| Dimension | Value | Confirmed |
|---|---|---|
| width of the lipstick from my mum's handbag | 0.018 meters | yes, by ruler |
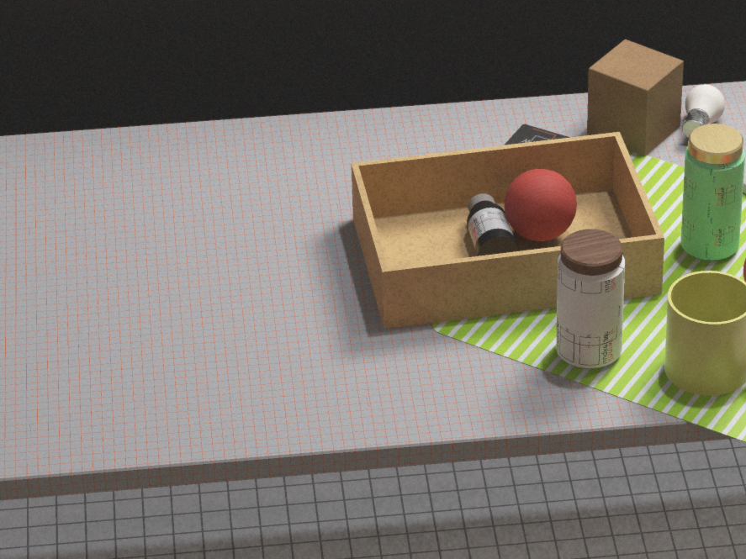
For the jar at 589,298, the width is 0.07 meters.
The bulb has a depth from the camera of 3.28 meters.
